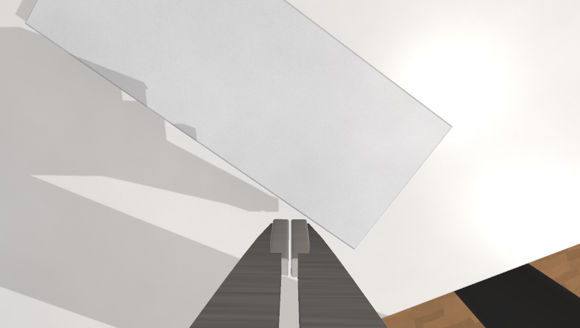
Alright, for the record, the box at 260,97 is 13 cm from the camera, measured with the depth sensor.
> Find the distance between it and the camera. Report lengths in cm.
13 centimeters.
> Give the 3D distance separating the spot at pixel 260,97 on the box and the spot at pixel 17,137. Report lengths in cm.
It comes to 12.8 centimeters.
